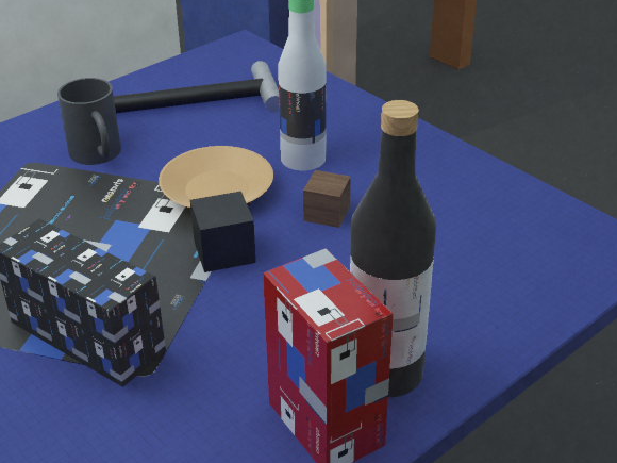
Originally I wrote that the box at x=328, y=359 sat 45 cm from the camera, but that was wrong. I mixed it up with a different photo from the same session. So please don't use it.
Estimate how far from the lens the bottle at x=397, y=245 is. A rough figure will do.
About 83 cm.
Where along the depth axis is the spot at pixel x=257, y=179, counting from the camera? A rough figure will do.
About 123 cm.
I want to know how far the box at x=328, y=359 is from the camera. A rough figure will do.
About 78 cm.
